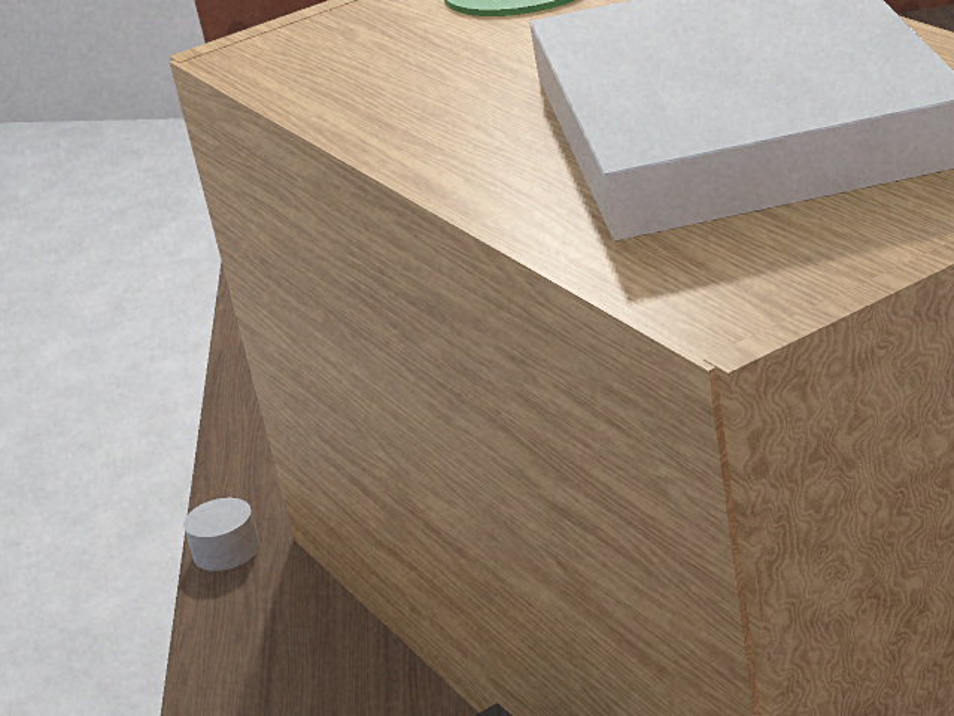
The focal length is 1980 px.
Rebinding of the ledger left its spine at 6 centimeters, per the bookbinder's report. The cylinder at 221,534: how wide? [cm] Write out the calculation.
Depth: about 125.7 cm
Endpoints: (190, 543), (254, 524)
Size in the image = sqrt((254 - 190)^2 + (543 - 524)^2) = 67 px
Real size = depth * size in the image / focal length = 125.7 * 67 / 1980 = 4.3 cm
